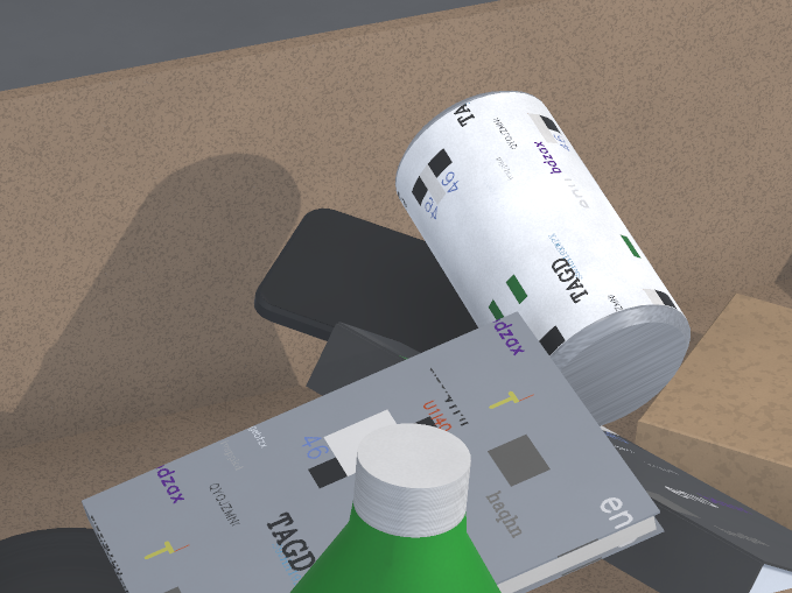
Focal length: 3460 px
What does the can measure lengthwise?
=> ~0.13 meters
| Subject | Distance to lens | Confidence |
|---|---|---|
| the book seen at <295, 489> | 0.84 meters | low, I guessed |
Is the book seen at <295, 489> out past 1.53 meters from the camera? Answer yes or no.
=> no
